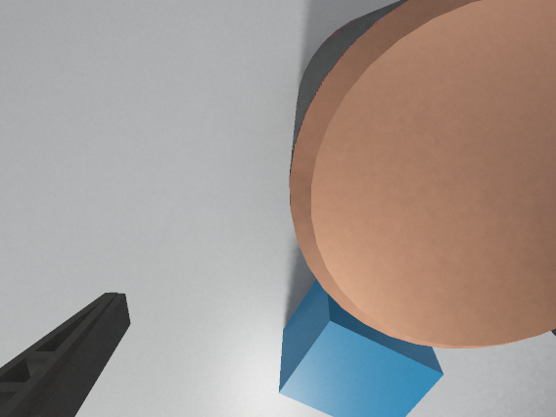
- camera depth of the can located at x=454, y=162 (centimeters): 7.3
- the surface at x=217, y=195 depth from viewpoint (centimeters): 19.5
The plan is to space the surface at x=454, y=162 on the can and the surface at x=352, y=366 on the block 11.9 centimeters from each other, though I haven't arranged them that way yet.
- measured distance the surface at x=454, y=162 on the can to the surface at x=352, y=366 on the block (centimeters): 12.6
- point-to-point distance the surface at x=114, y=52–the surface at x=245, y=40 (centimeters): 5.5
